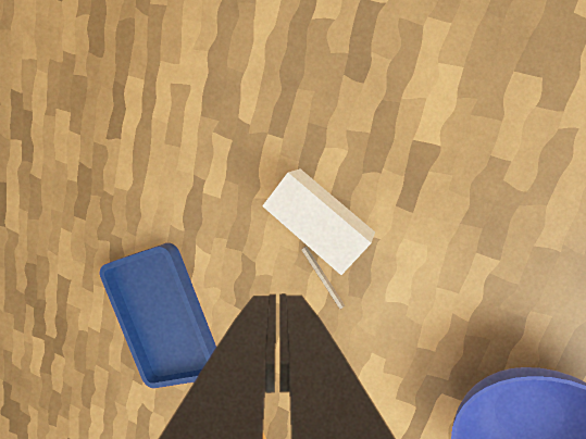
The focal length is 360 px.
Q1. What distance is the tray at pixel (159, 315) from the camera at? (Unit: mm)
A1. 441

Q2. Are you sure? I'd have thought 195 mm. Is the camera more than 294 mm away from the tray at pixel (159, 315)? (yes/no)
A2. yes

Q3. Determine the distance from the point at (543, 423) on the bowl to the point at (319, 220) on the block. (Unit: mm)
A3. 270

